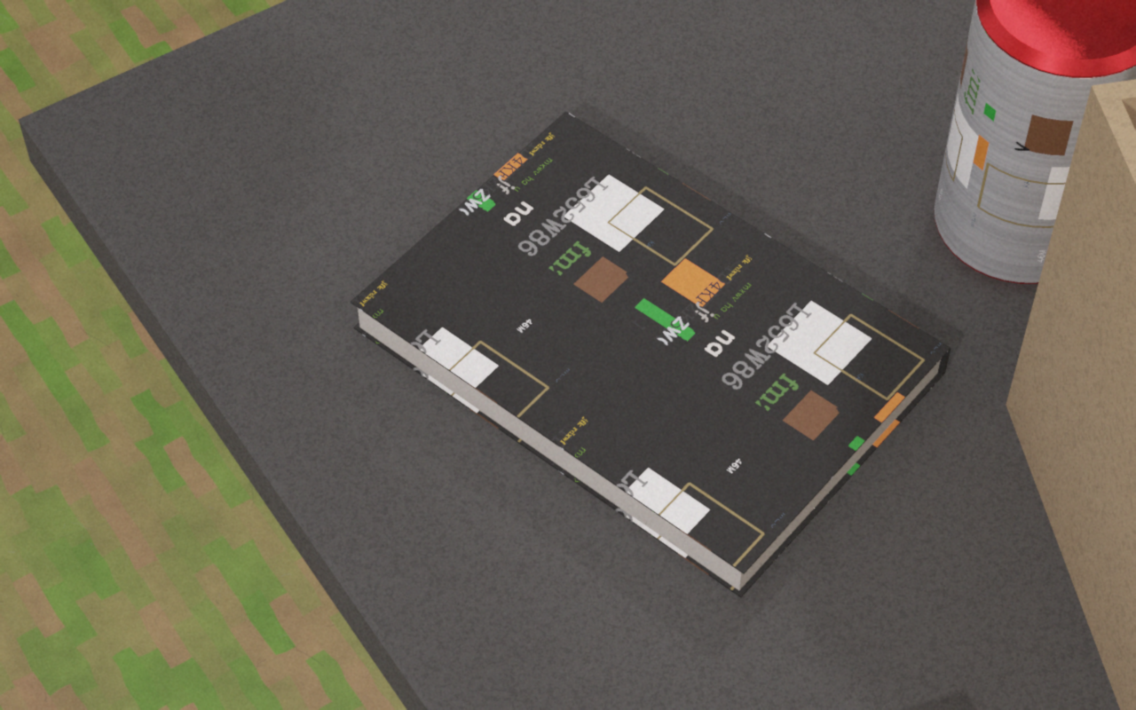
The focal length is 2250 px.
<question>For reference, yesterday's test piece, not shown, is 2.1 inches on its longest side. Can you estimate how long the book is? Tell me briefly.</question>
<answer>close to 7.3 inches</answer>
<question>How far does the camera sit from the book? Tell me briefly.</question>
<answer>It's roughly 32.6 inches from the lens.</answer>
